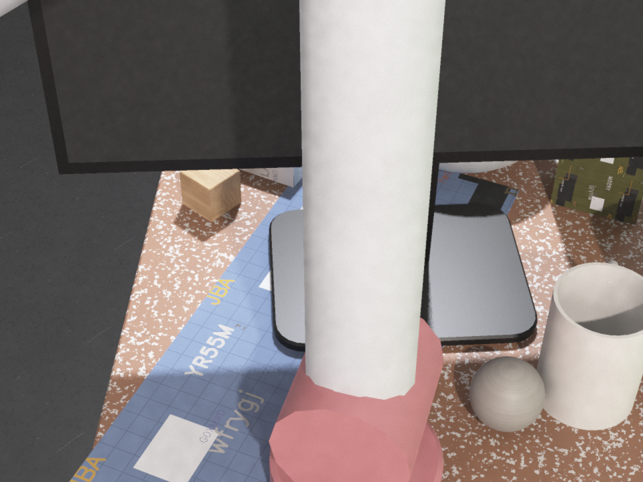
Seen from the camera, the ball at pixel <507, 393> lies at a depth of 0.82m.
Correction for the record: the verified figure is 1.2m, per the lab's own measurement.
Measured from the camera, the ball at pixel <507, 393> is 1.2m away.
